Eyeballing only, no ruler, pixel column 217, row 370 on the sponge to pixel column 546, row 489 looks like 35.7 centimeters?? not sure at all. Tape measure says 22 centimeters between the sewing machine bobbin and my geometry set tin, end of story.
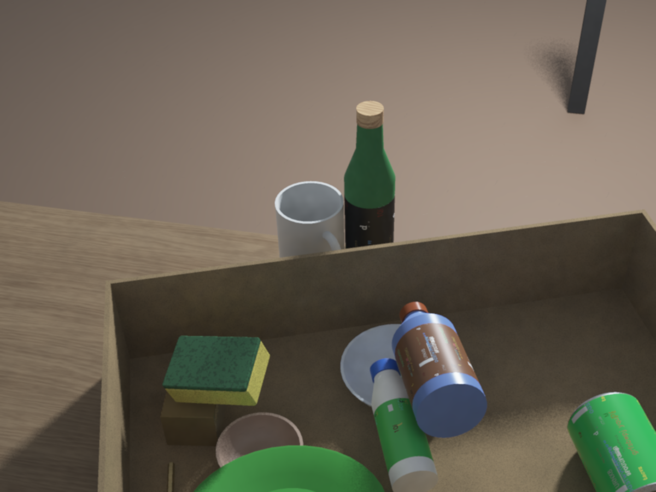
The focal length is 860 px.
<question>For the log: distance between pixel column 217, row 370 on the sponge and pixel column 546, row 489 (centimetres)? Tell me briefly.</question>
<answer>It comes to 34 centimeters.</answer>
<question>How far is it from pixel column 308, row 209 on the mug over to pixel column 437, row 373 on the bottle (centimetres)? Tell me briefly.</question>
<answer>About 34.4 centimeters, straight-line.</answer>
